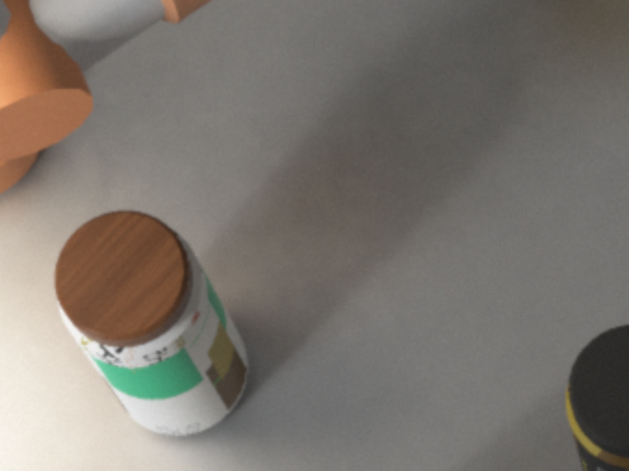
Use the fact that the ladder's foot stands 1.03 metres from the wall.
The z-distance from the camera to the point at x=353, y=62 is 1.77 metres.
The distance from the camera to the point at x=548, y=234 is 1.72 metres.
